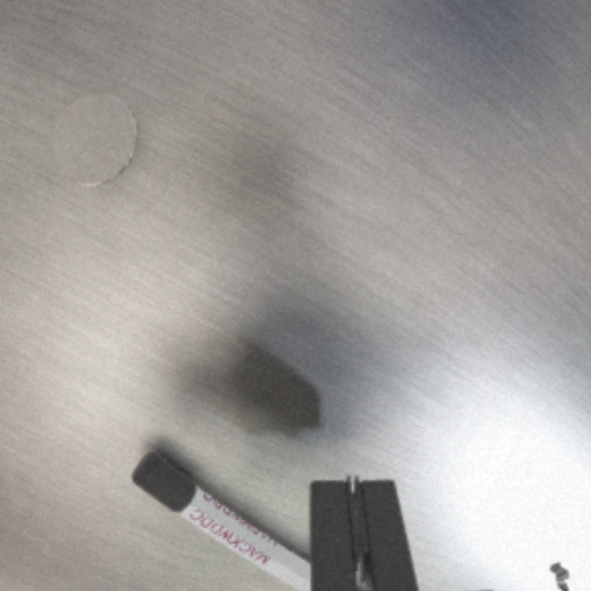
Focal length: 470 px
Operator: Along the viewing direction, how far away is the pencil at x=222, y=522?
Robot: 10 centimeters.
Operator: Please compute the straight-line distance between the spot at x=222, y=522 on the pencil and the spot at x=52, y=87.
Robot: 10.5 centimeters.
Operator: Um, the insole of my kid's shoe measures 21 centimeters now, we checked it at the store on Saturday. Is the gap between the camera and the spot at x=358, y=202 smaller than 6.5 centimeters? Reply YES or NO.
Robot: NO.
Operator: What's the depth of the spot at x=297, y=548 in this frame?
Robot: 11.3 centimeters.
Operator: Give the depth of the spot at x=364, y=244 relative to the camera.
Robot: 9.6 centimeters.
